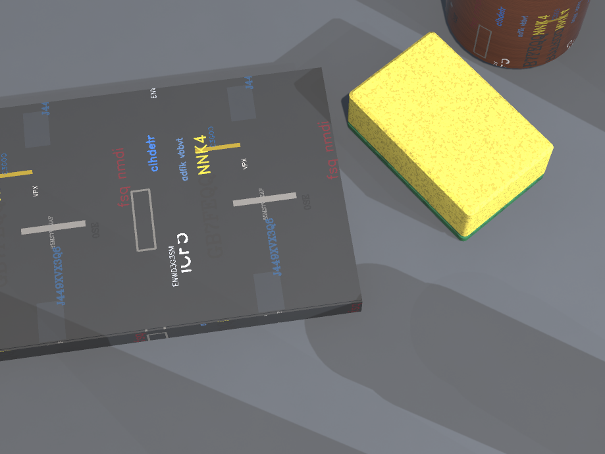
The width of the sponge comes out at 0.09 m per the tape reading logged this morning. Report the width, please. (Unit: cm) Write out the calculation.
Actual span = 9.0 cm (your figure)
Answer: 9.0 cm
